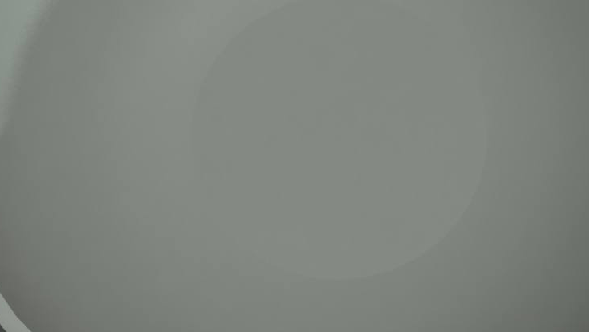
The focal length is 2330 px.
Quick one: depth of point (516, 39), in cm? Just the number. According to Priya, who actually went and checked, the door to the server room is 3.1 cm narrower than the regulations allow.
46
